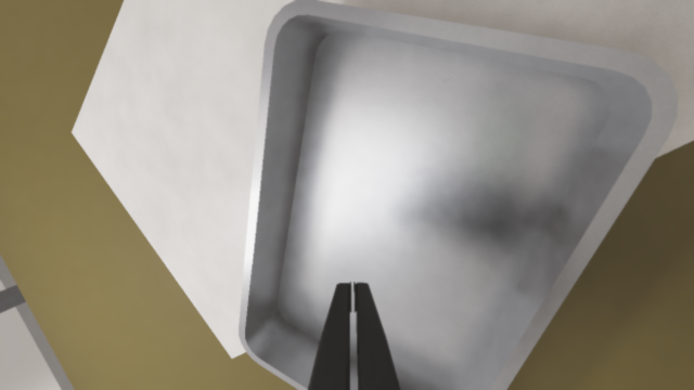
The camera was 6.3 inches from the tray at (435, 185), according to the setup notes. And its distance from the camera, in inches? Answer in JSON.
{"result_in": 6.3}
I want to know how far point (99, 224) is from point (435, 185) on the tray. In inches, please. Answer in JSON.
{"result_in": 14}
